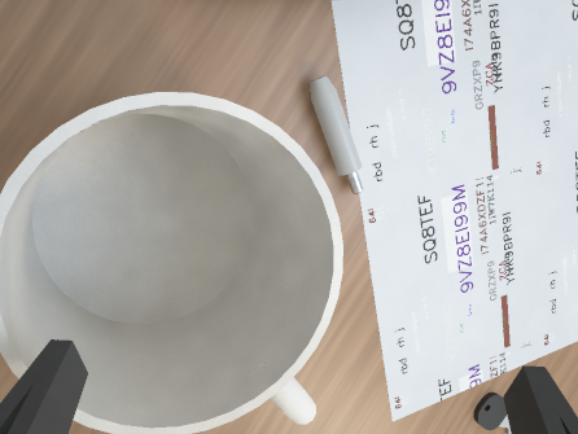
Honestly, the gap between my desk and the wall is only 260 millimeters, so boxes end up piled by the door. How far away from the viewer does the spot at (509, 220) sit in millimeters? 272 millimeters.
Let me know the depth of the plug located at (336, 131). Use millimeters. Looks like 216 millimeters.
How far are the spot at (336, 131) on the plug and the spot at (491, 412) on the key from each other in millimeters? Roughly 192 millimeters in a straight line.
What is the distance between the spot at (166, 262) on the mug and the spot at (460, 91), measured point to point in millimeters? Looks like 160 millimeters.
